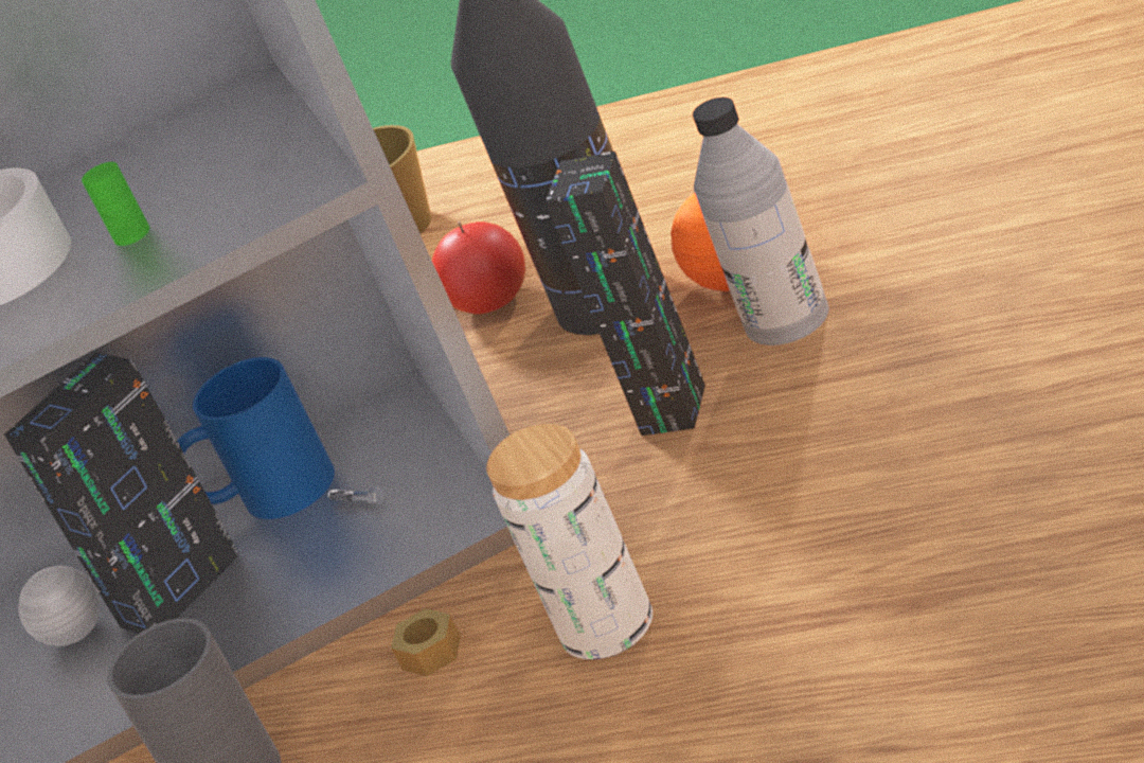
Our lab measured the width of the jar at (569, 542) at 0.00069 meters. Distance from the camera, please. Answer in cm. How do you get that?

0.00069 meters can't be right, so I'll go by the picture.
True span ≈ 6.1 cm
Opposite edges: (524, 562), (615, 521)
Span in the image = √((615 − 524)² + (562 − 521)²) = 100 px
Focal length ≈ 2310 px
Depth = focal length × true span ÷ span in the image = 2310 × 6.1 ÷ 100 = 140.9 cm
